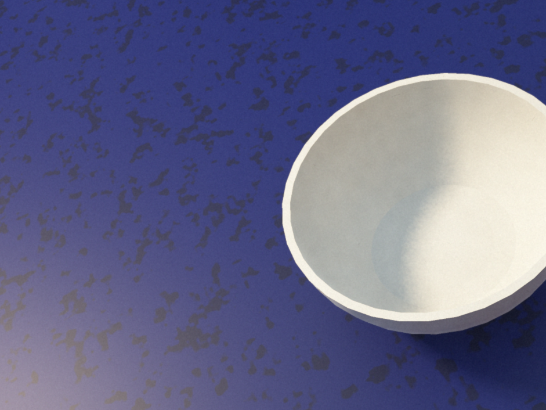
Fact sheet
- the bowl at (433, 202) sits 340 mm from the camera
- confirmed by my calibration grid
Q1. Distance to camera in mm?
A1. According to the information above, 340 mm.

